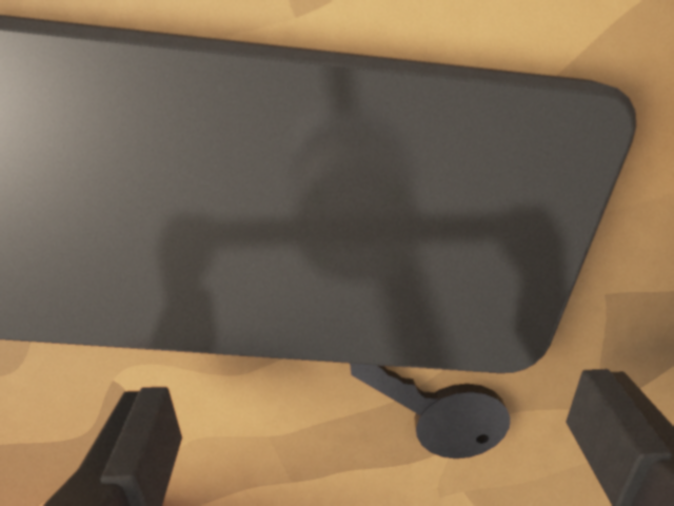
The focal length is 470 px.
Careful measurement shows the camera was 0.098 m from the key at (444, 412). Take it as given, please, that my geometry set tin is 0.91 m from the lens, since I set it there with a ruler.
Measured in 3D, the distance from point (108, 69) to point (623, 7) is 0.07 m.
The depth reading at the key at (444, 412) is 0.098 m.
